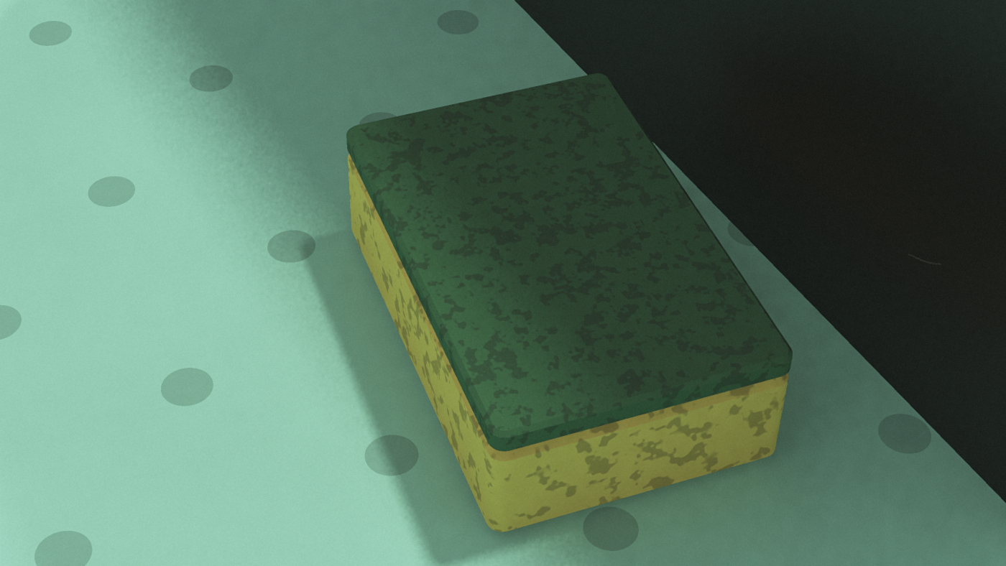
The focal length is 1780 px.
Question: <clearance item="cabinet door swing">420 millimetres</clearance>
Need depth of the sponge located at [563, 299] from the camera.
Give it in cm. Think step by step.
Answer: Real size ≈ 7.1 cm
Edge pixels: (412, 359), (707, 224)
Size in pixels = √((707 - 412)² + (359 - 224)²) = 324 px
Distance from the camera = focal length × real size / size in pixels = 1780 × 7.1 / 324 = 39.0 cm
